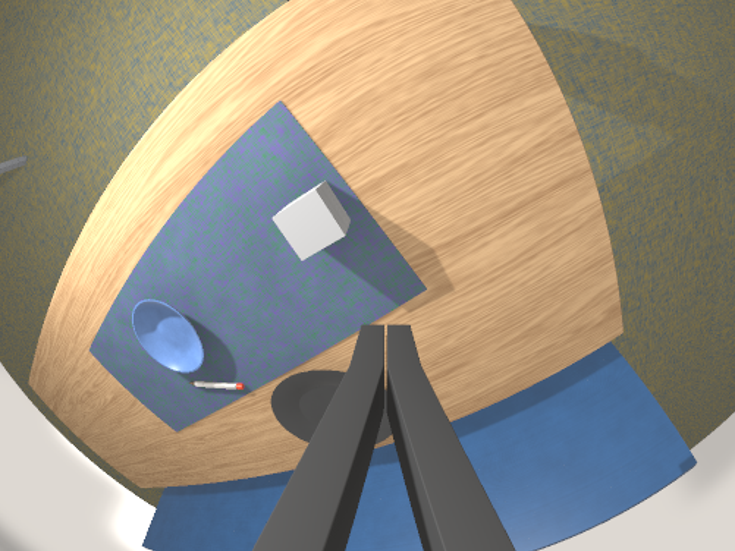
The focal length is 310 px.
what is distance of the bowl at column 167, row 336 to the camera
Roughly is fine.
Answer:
17 inches.
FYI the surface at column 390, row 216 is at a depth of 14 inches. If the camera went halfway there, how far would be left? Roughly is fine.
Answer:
7 inches.
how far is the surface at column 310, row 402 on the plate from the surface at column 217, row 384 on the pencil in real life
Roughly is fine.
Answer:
7 inches.
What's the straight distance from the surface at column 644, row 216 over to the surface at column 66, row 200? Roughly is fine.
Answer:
104 inches.
